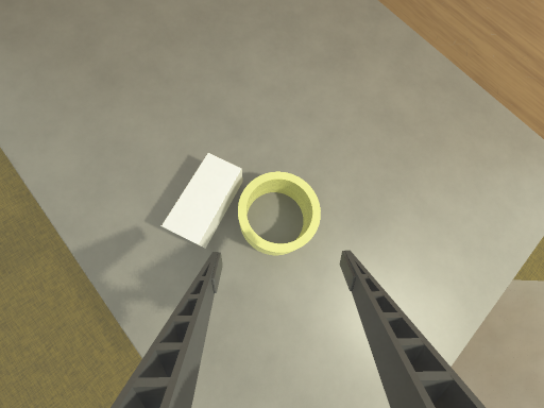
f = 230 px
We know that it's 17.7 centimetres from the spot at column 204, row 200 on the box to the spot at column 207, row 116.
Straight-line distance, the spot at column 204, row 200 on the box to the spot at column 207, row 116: 17.7 centimetres.
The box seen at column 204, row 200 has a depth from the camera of 30.7 centimetres.
